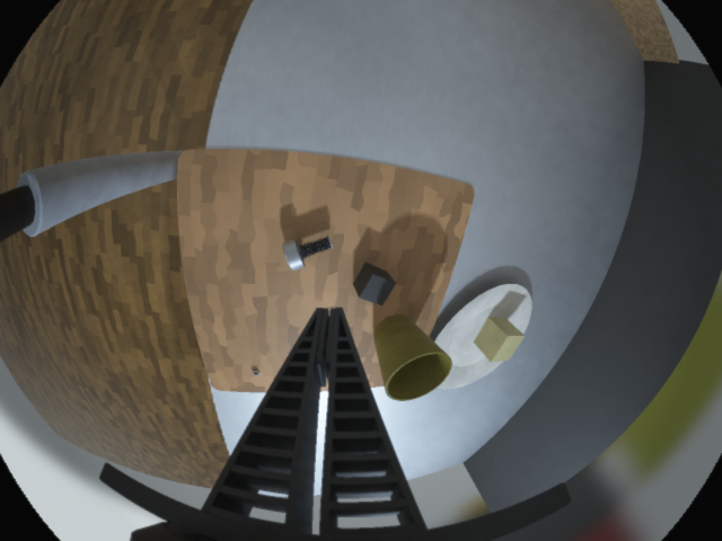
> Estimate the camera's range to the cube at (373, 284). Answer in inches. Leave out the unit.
10.3
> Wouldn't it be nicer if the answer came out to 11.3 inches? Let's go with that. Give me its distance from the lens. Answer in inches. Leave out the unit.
10.3
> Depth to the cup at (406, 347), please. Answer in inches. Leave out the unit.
10.3
